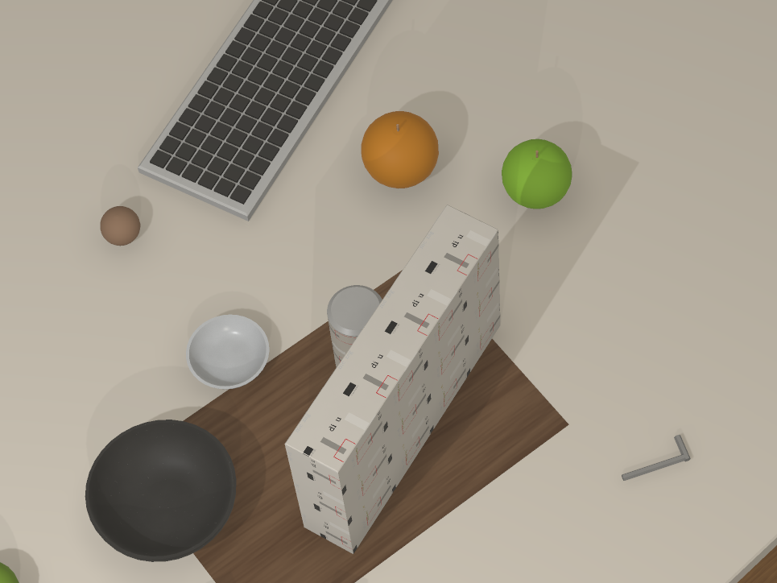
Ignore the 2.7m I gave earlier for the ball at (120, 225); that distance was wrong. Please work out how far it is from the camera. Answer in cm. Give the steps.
Physical size: about 3.9 cm
Edges: (100, 225), (139, 225)
Size in pixels = 139 - 100 = 39 px
Focal length: about 2150 px
Distance from the camera = focal length * physical size / size in pixels = 2150 * 3.9 / 39 = 215.0 cm
